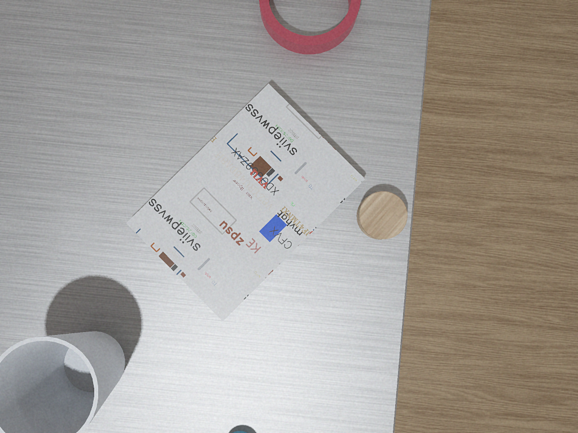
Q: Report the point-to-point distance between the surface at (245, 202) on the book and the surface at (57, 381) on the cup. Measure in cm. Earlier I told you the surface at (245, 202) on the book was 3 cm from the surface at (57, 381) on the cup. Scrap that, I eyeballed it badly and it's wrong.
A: They're about 23 cm apart.
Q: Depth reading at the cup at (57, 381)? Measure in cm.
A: 49 cm, roughly.
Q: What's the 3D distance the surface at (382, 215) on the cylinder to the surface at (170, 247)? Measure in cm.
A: ~19 cm
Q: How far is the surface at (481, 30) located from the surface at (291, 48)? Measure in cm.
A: Straight line: 83 cm.
